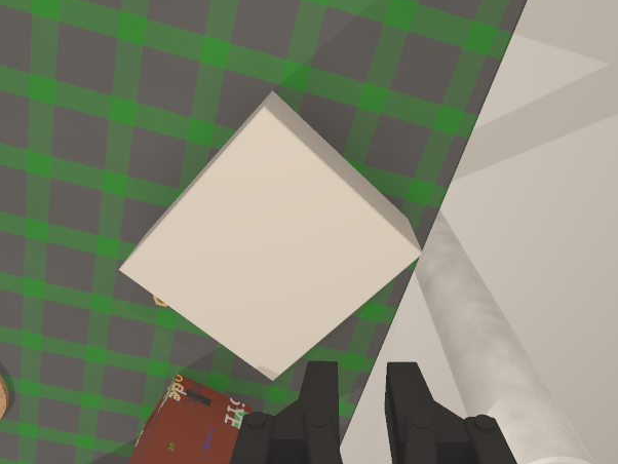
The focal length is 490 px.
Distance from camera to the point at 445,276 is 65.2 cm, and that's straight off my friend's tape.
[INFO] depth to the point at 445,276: 65.2 cm
